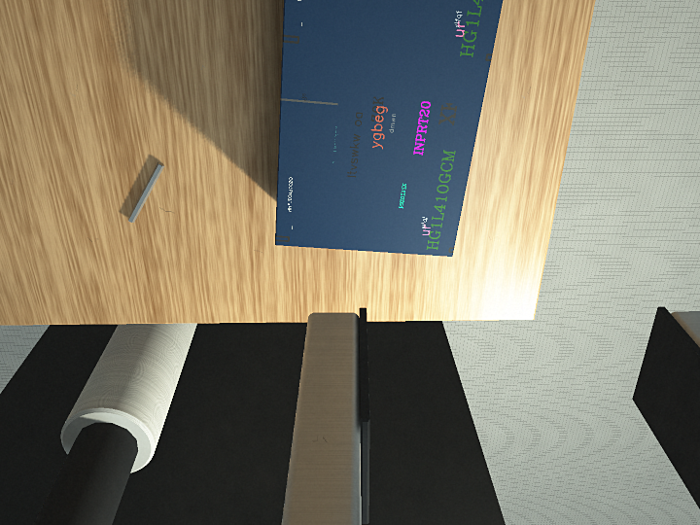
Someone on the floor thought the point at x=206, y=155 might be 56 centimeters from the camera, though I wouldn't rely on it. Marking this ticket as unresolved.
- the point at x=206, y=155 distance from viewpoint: 47 centimeters
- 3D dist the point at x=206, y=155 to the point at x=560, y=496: 153 centimeters
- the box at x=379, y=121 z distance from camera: 38 centimeters
